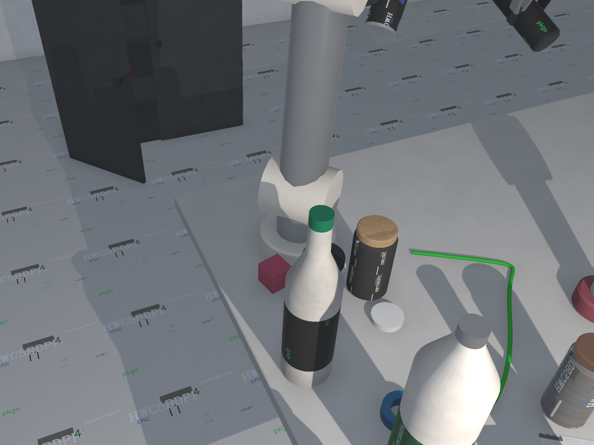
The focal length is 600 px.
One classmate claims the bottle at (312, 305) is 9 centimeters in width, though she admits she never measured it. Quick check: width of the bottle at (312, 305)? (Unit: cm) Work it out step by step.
Depth ~ 76.3 cm
Edges: (284, 294), (342, 298)
Apparent size = sqrt((342 - 284)**2 + (298 - 294)**2) = 58 px
Physical size = depth * apparent size / focal length = 76.3 * 58 / 600 = 7.4 cm
